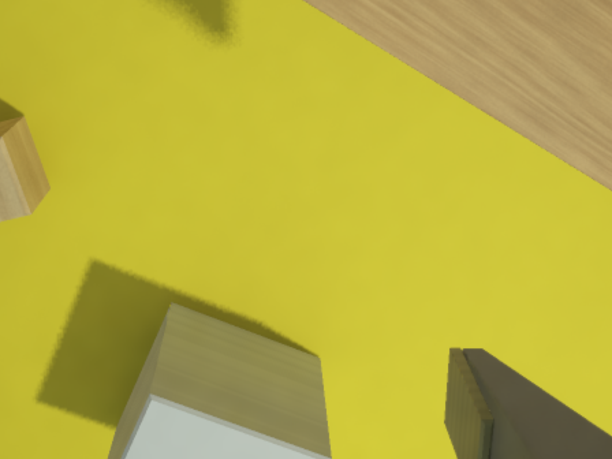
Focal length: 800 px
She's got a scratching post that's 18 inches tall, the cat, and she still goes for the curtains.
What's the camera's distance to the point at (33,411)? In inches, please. 11 inches
